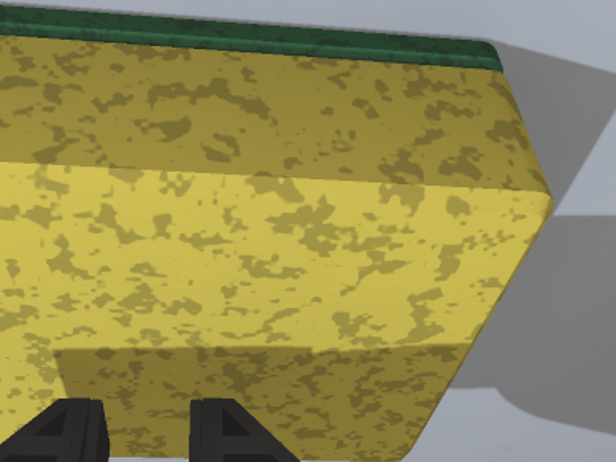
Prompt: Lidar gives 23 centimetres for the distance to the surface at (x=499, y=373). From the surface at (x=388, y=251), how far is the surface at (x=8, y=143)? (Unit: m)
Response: Taking depth into account, the surface at (x=388, y=251) and the surface at (x=8, y=143) are 0.057 m apart.

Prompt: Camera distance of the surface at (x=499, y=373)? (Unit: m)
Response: Seen from the camera, the surface at (x=499, y=373) lies at a depth of 0.23 m.

